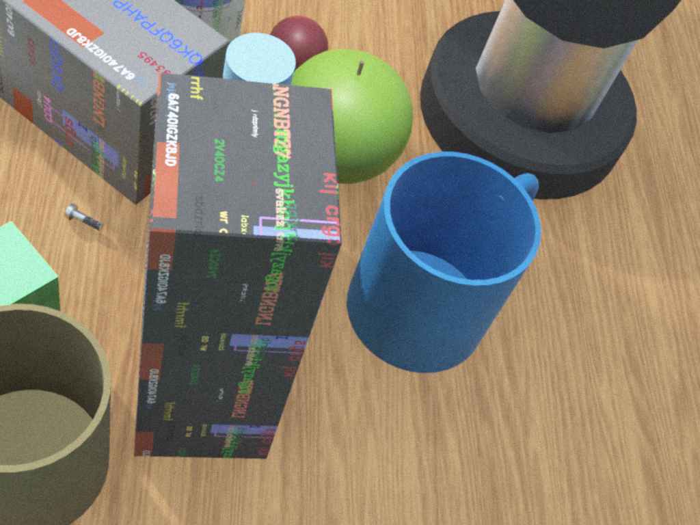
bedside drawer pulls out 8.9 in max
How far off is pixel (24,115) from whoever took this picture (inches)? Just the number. 24.2
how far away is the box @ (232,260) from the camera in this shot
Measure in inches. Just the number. 14.6
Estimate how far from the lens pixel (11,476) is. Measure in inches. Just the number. 16.4
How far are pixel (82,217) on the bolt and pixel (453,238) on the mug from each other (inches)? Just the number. 8.4
